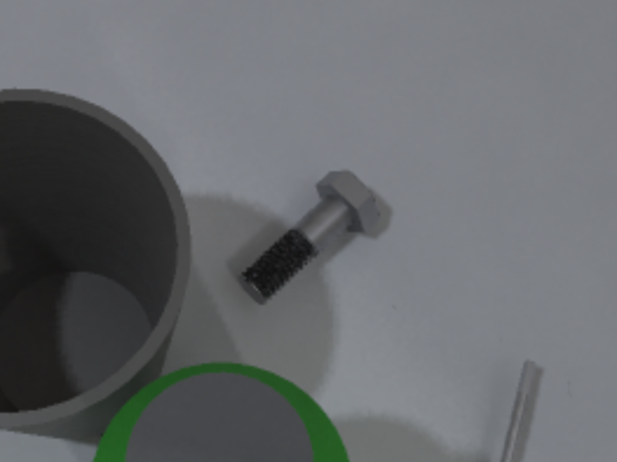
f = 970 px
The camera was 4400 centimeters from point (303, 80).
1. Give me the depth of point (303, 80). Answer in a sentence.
I think there's been a mix-up: it looks like 32.7 centimeters, not 4400 centimeters.
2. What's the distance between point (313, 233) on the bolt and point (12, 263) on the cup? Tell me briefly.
Roughly 8.8 centimeters.
